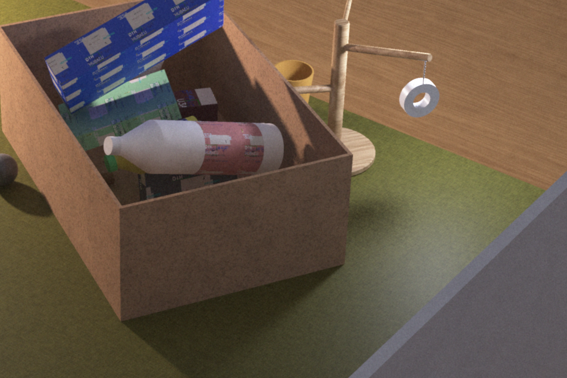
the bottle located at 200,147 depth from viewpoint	2.94 meters
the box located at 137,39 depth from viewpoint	2.92 meters
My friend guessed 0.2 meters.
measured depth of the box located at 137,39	2.92 meters
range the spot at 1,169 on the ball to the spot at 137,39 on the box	0.39 meters
